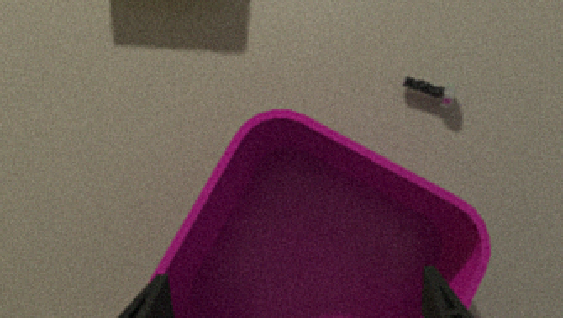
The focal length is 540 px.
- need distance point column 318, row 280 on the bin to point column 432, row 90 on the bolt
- Around 9.4 cm.
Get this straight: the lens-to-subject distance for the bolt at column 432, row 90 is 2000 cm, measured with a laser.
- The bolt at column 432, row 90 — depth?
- It looks closer to 22.9 cm, so I'd double-check that 2000 cm.
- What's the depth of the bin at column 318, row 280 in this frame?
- 22.5 cm from the camera.
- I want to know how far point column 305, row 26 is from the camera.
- The depth is 24.5 cm.
